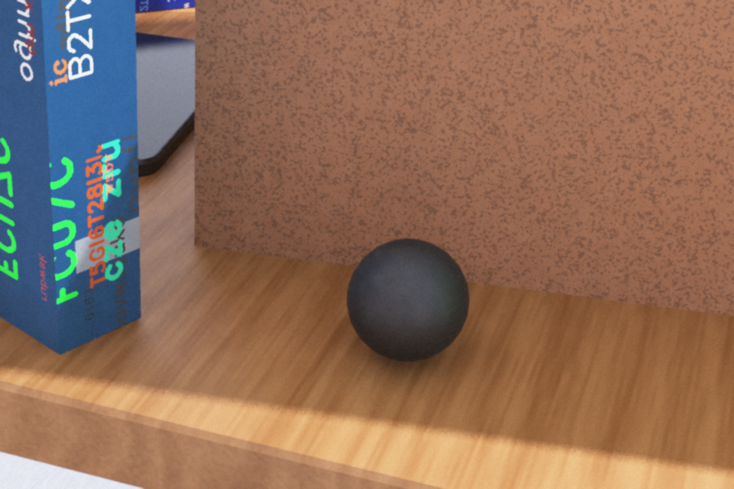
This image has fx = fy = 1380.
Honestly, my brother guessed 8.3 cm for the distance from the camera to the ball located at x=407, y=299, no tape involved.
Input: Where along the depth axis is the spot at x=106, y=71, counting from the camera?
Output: Approximately 44.6 cm.
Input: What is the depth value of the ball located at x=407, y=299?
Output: Approximately 46.1 cm.
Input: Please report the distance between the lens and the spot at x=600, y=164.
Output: Approximately 50.9 cm.
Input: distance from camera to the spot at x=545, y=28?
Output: Approximately 48.9 cm.
